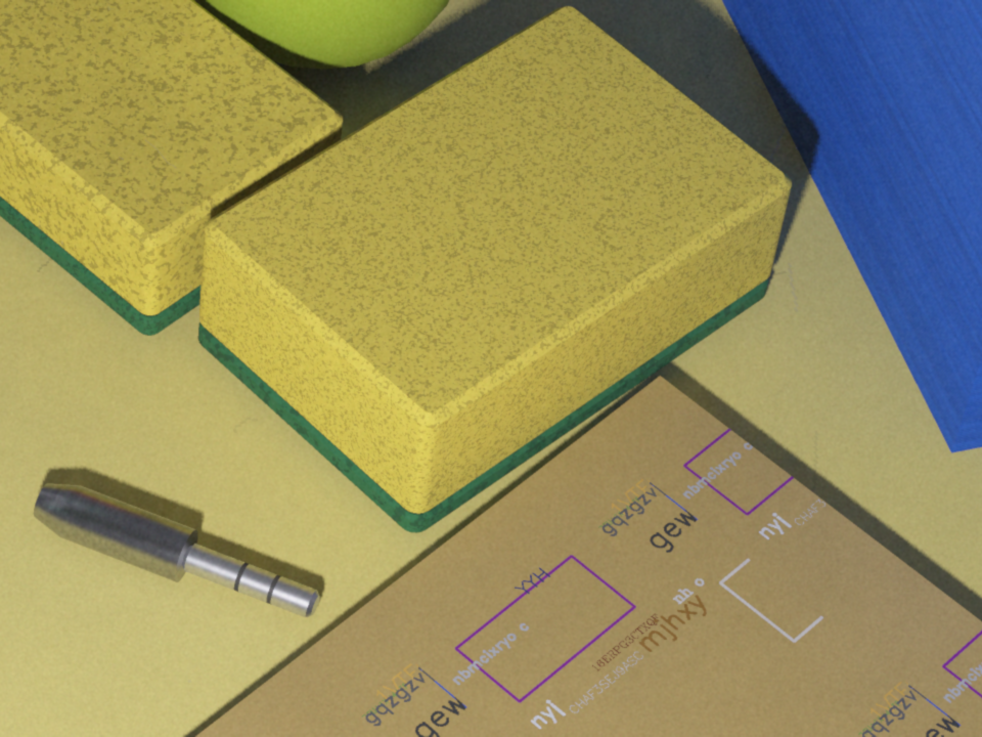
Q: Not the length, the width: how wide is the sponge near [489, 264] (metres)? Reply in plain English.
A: For the sponge near [489, 264], the width is 0.082 m.
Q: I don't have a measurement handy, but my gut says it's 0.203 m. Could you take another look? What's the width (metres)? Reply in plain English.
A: The sponge near [489, 264] has a width of 0.082 m.
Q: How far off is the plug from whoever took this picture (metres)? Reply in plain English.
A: The plug has a depth from the camera of 0.752 m.
